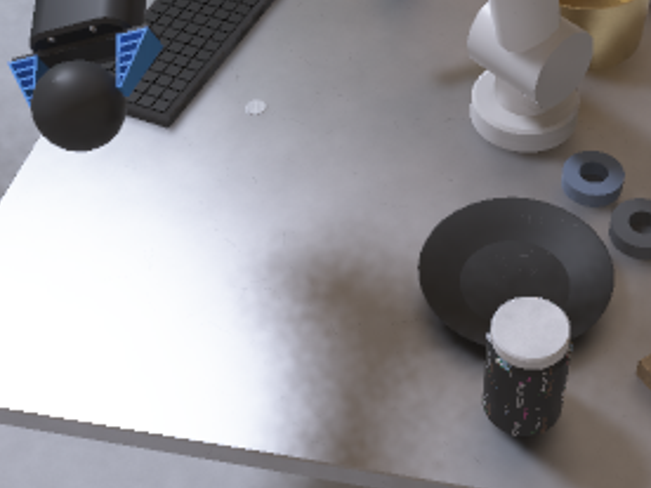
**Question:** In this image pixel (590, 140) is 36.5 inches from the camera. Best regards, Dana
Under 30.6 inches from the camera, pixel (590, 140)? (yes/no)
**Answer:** no

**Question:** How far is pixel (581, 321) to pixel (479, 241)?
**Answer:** The Euclidean distance from pixel (581, 321) to pixel (479, 241) measures 4.1 inches.

